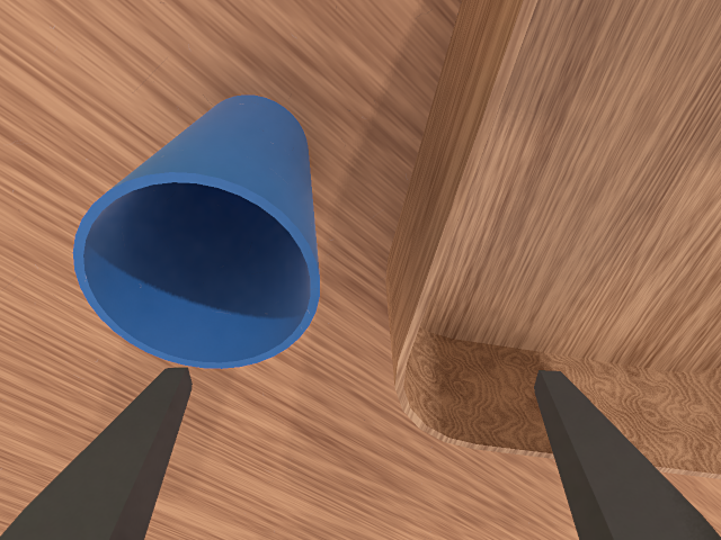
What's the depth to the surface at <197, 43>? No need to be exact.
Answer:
Approximately 0.22 meters.
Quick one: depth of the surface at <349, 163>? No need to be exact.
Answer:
Approximately 0.26 meters.
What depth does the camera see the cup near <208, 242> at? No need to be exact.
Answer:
Approximately 0.23 meters.
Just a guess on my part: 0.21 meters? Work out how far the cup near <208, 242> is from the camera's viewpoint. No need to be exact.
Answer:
Approximately 0.23 meters.
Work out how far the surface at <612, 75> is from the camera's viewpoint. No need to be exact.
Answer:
Approximately 0.23 meters.
